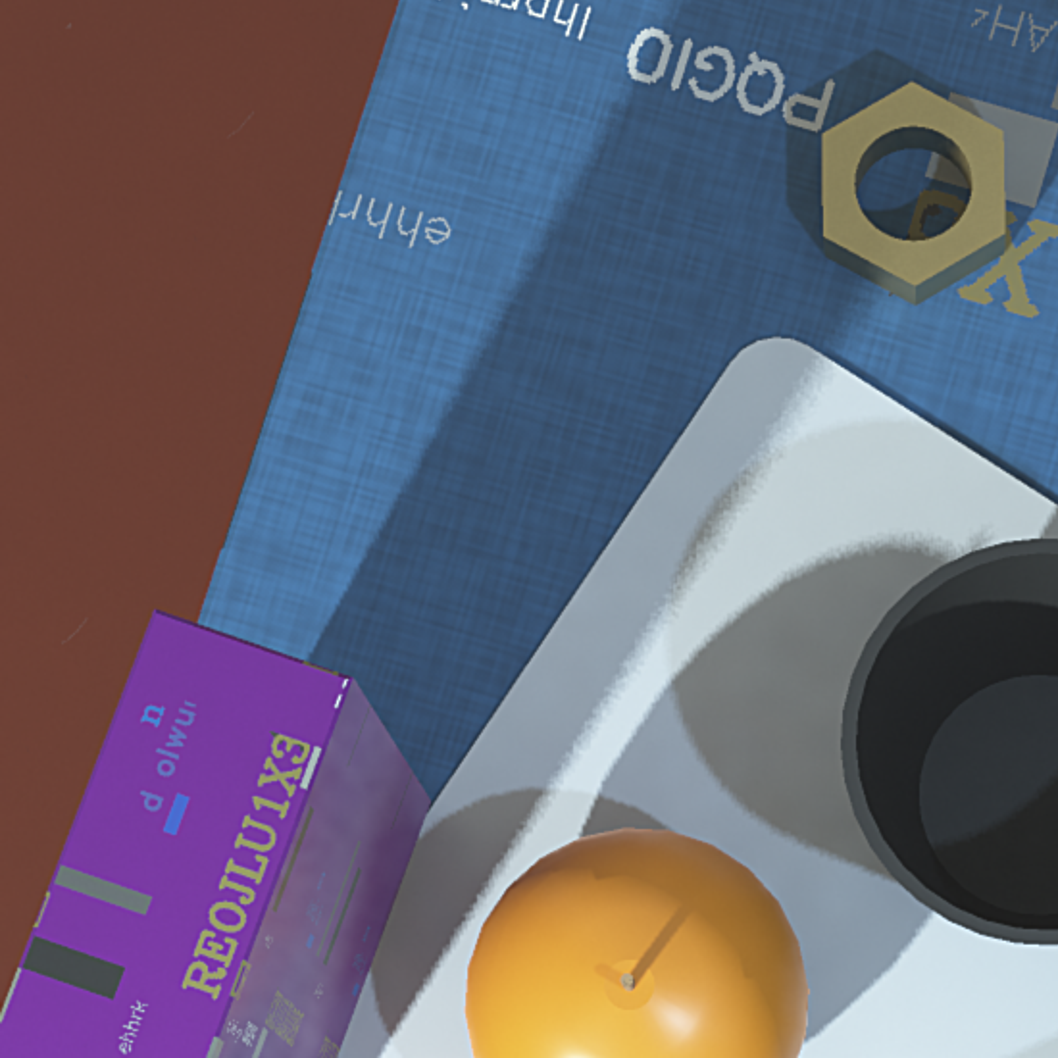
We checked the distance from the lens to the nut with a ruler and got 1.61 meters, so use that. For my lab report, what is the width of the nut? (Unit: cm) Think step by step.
Depth = 161.0 cm, as given
Opposite edges: (824, 196), (1003, 192)
Apparent size = sqrt((1003 - 824)**2 + (196 - 192)**2) = 179 px
Focal length ~ 6120 px
Actual size = depth * apparent size / focal length = 161.0 * 179 / 6120 = 4.7 cm
